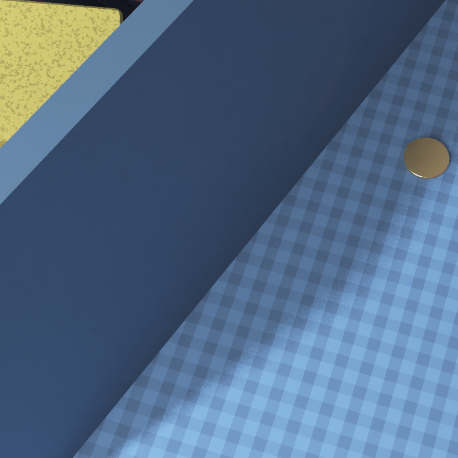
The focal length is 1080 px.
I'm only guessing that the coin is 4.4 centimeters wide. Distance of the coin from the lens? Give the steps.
Real span ≈ 2.4 cm
Edges: (403, 158), (448, 158)
Span in pixels = 448 − 403 = 45 px
Depth = focal length × real span ÷ span in pixels = 1080 × 2.4 ÷ 45 = 57.6 cm
